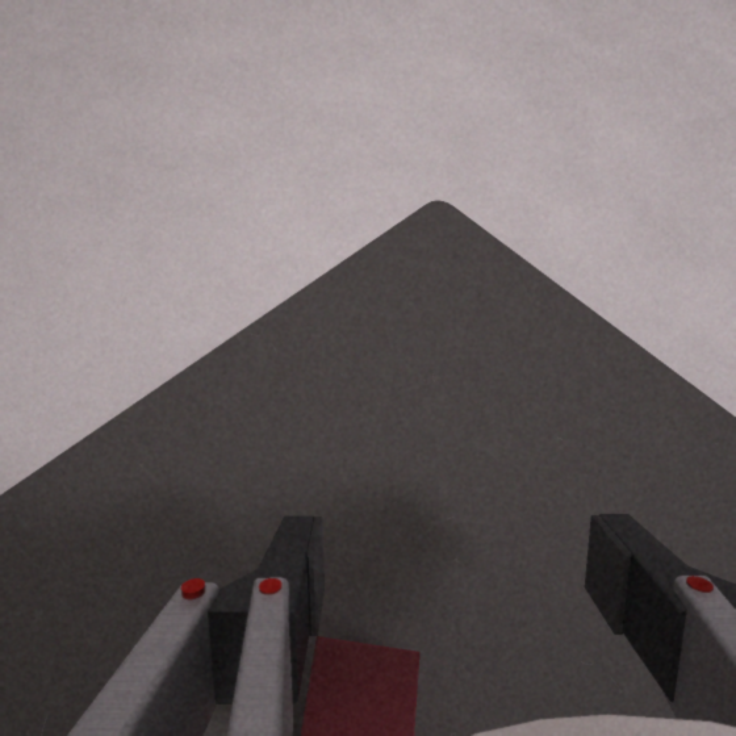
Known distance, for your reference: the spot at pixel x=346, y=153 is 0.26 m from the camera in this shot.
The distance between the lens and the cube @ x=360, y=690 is 0.13 m.
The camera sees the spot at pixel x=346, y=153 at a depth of 0.26 m.
